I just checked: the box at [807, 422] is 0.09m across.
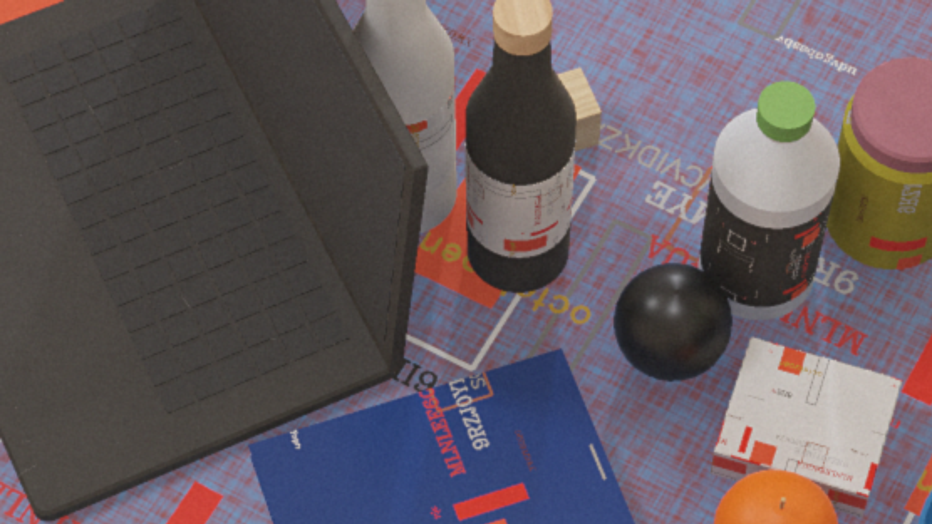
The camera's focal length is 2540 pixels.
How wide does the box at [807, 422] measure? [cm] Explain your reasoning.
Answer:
Actual size ≈ 9.0 cm, as given
So the width is 9.0 cm.
